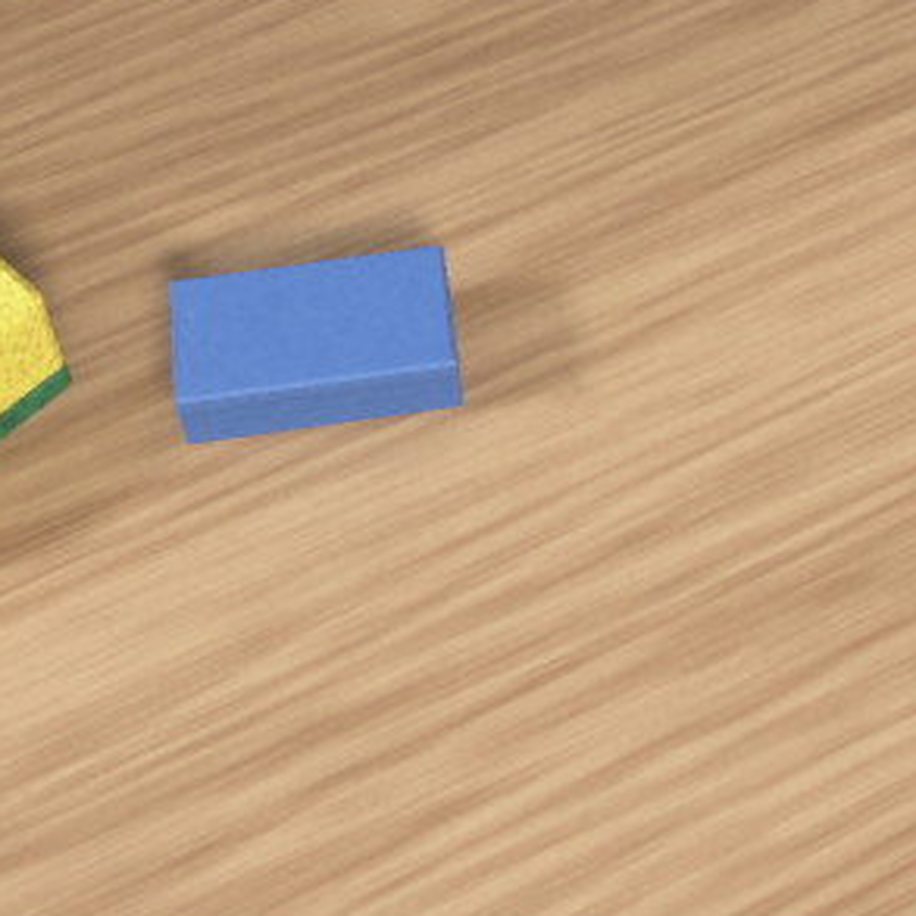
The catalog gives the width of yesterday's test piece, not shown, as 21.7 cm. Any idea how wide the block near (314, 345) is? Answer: Roughly 3.1 cm.
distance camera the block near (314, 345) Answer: That's 47.2 cm.
